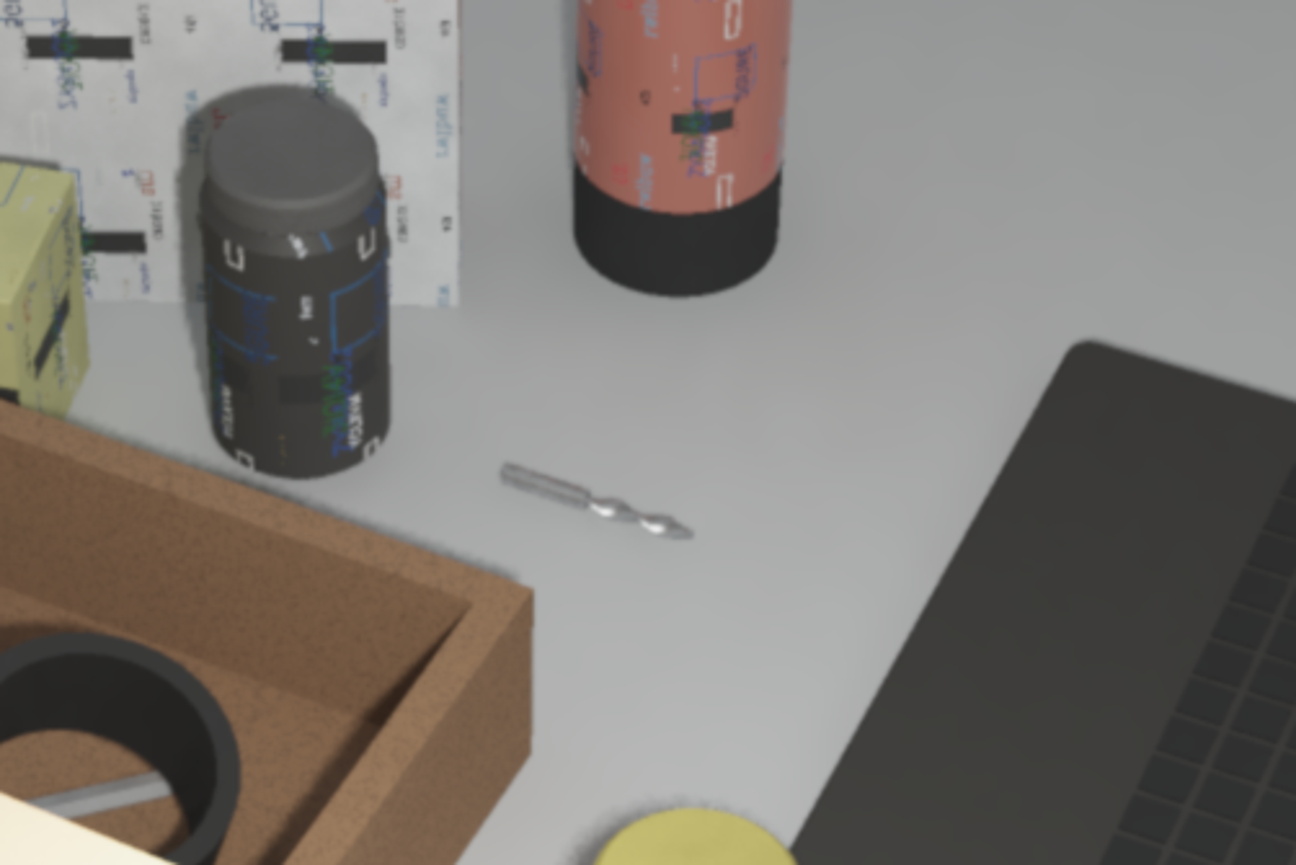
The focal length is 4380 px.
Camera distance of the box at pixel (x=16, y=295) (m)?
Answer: ~1.44 m
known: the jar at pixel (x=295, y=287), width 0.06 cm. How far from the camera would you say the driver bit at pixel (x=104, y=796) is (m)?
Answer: ~1.39 m
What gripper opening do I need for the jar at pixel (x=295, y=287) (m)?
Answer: I think there's been a mix-up: it looks like 0.06 m, not 0.06 cm.
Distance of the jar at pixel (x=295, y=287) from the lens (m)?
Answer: ~1.44 m
